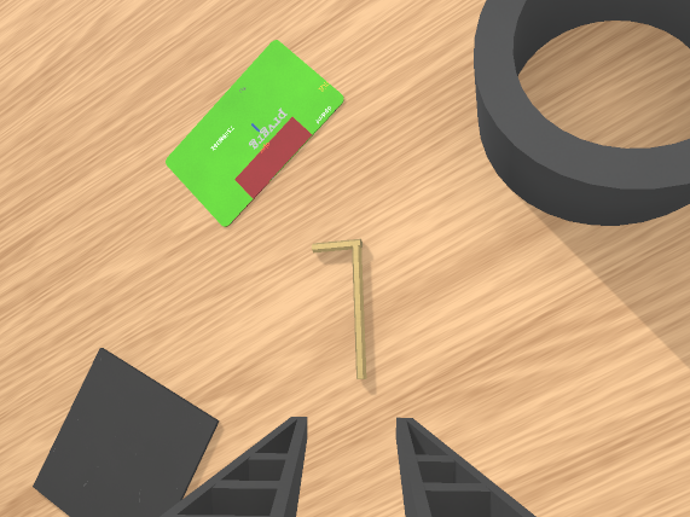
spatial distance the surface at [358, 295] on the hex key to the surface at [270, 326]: 45mm
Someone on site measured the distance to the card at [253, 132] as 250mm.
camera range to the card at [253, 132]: 250mm
